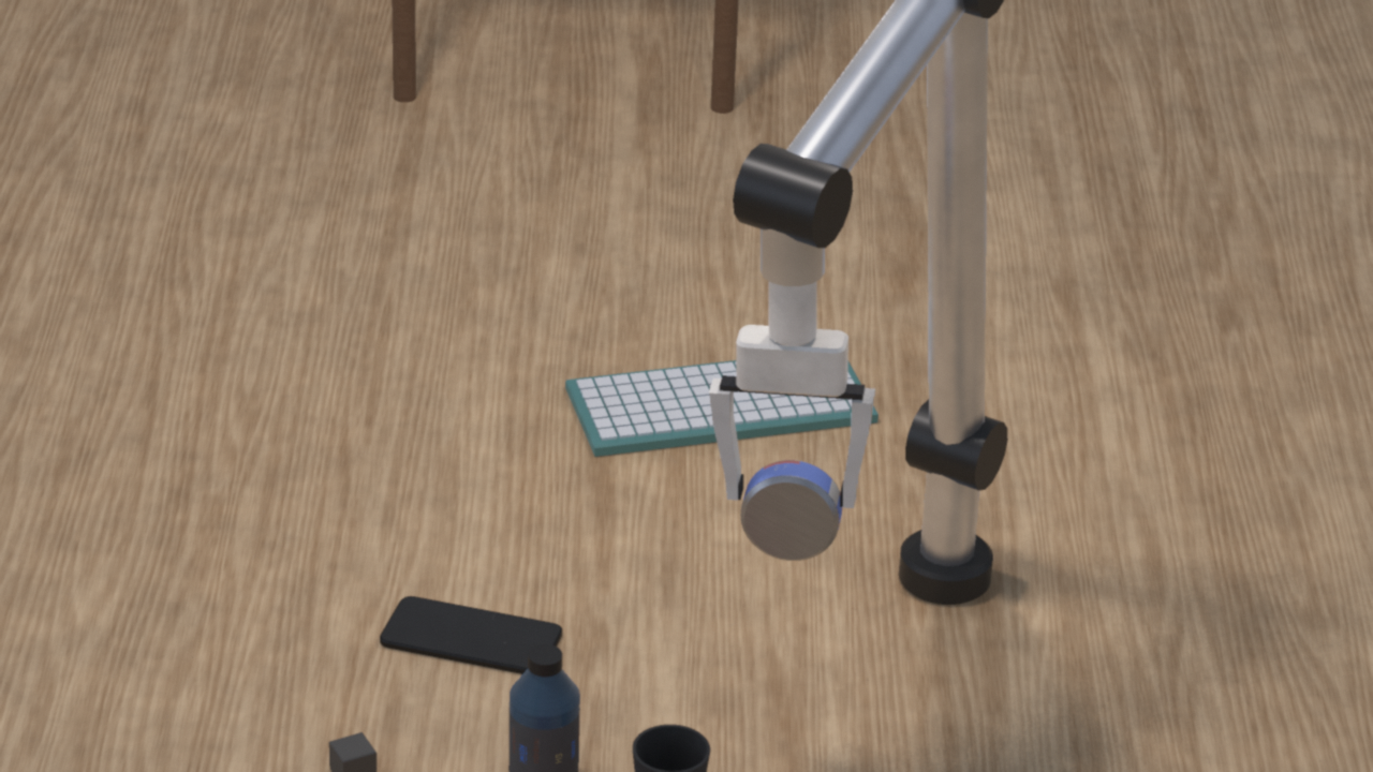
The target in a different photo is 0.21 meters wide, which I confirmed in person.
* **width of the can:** 0.08 meters
